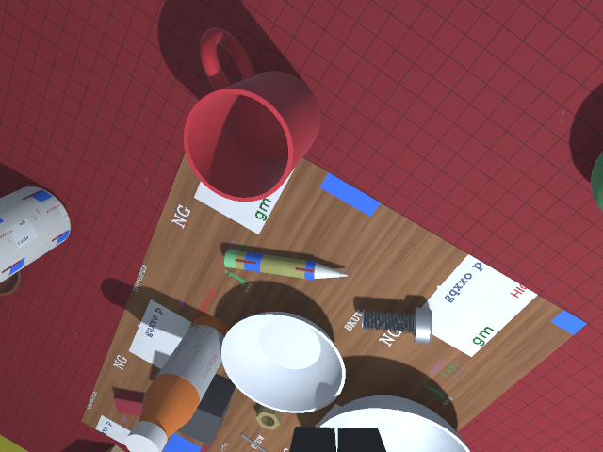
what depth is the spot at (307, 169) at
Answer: 36.4 centimetres.
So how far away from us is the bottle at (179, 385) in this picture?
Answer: 37.7 centimetres or so.
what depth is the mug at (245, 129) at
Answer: Looks like 35.6 centimetres.
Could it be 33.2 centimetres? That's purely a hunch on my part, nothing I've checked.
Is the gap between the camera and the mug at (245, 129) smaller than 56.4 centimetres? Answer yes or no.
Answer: Yes.
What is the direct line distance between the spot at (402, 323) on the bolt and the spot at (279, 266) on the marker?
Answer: It's about 12.3 centimetres.
